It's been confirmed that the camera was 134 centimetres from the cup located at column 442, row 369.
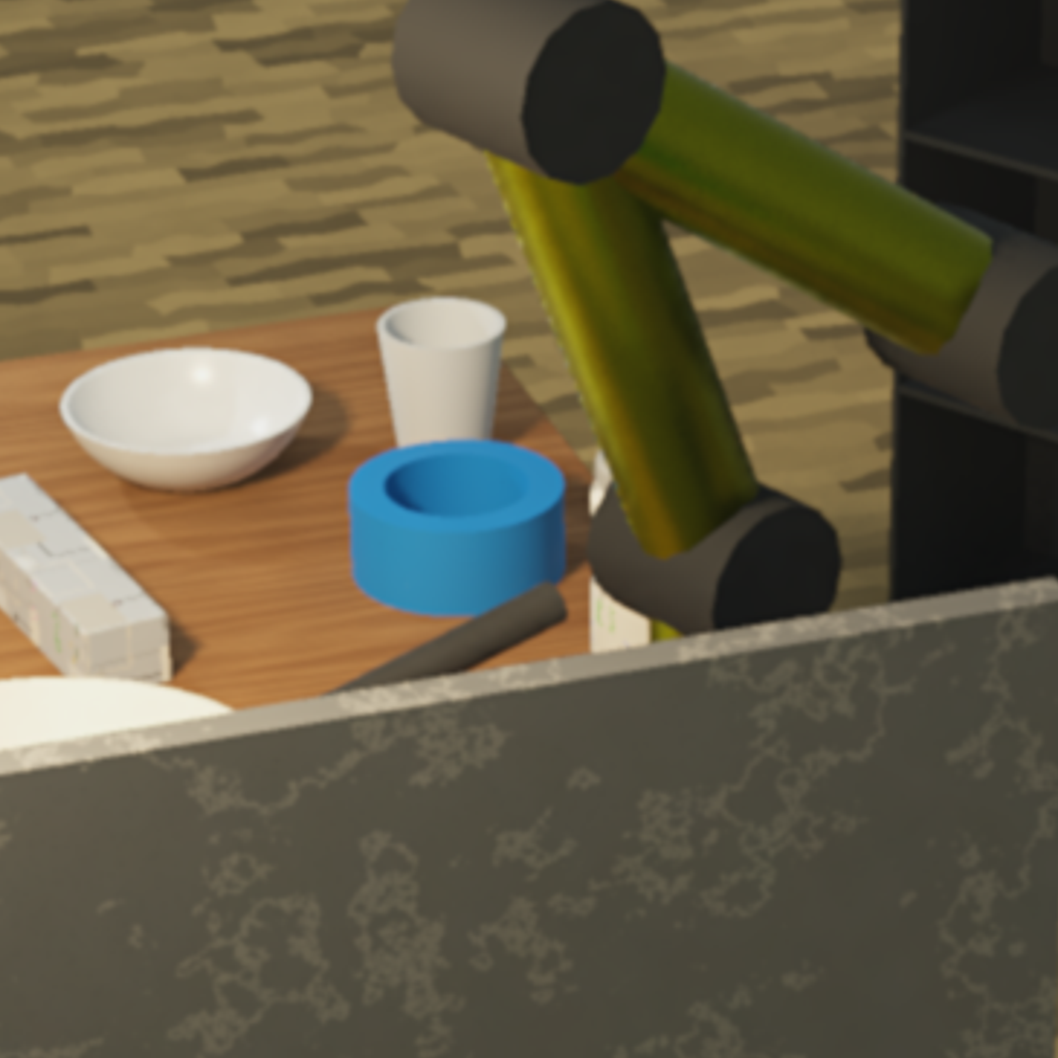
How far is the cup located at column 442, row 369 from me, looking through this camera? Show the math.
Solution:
Depth ≈ 134.0 cm (from the question)
There's nothing to calculate: the depth is 134.0 cm.
